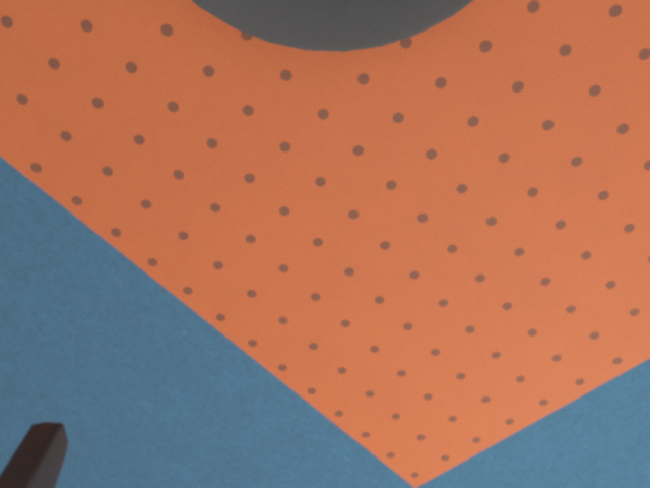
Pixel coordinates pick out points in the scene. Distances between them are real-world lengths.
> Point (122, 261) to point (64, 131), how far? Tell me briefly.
I'd say 110.9 cm.
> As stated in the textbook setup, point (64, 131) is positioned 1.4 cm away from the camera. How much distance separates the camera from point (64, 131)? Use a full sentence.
Roughly 34.5 cm. The 1.4 cm figure must have the wrong number or unit.
